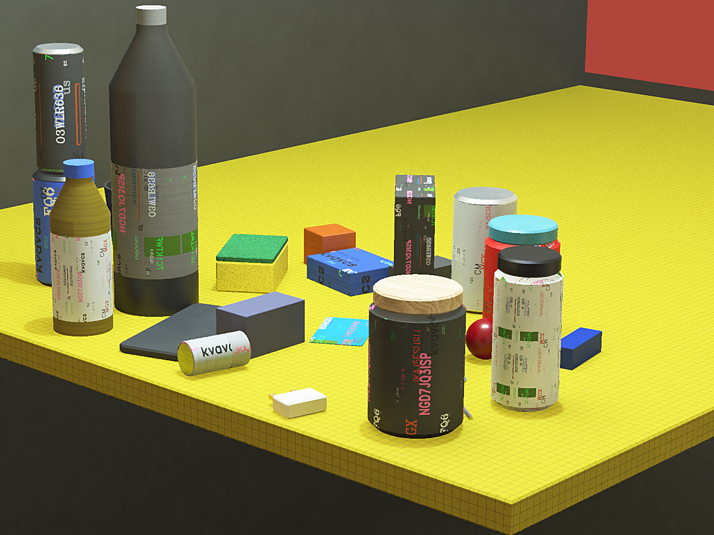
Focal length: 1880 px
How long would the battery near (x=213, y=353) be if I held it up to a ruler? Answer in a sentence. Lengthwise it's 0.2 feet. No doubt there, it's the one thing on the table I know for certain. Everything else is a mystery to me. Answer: The span of the battery near (x=213, y=353) along its longest direction is 0.2 feet.
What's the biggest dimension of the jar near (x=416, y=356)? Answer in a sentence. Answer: The longest visible dimension of the jar near (x=416, y=356) is 0.4 feet.
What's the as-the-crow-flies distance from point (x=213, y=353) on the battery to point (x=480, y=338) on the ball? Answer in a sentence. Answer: The vector from point (x=213, y=353) on the battery to point (x=480, y=338) on the ball has a length of 0.7 feet.
